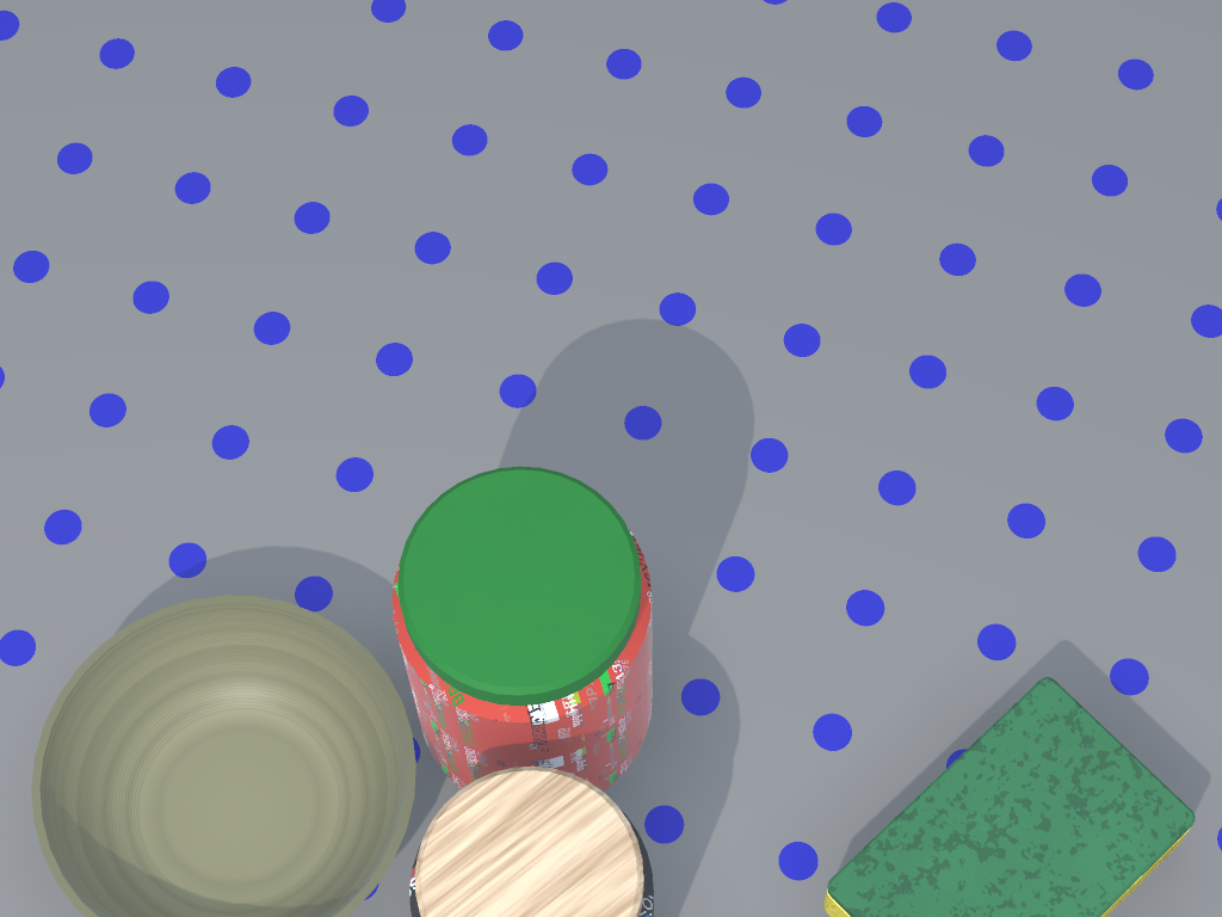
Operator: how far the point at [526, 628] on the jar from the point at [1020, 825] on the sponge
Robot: About 20cm.
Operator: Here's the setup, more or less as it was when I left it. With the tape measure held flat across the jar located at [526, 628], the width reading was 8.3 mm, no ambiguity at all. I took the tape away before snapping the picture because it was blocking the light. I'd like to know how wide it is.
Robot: That 8.3 mm doesn't fit this picture. I'd estimate 8.3cm.
